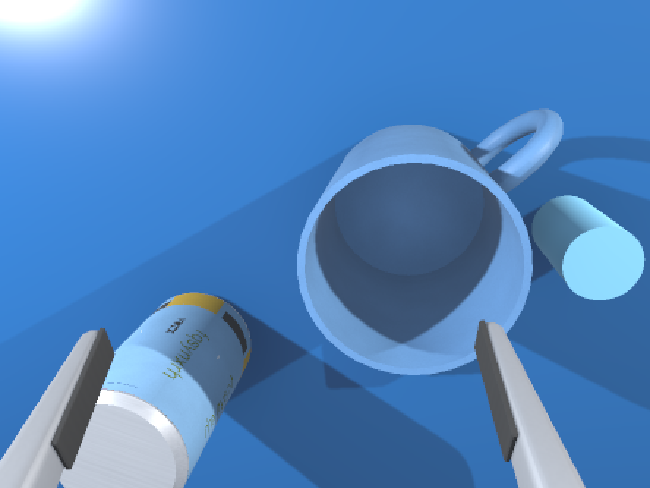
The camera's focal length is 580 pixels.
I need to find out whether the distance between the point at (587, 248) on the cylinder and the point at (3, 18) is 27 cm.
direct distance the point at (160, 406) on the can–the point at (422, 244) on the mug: 17 cm
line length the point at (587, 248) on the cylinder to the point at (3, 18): 33 cm
